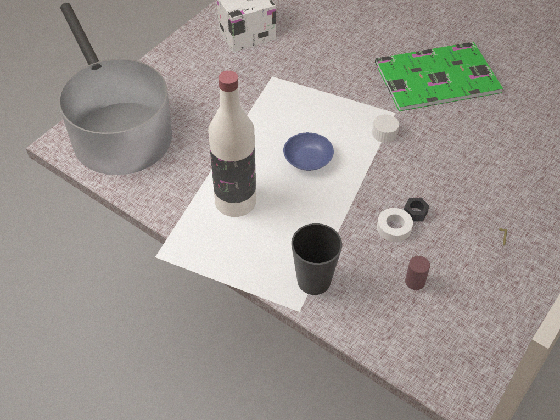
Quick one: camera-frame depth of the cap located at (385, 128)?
Maybe 1.51 meters.
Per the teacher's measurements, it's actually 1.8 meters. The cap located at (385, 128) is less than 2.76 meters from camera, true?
yes
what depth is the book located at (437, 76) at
The camera is 1.94 meters from the book located at (437, 76).
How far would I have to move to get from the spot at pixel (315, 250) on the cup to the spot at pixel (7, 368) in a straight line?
1.39 meters
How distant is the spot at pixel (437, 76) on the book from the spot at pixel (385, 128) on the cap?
It comes to 0.25 meters.
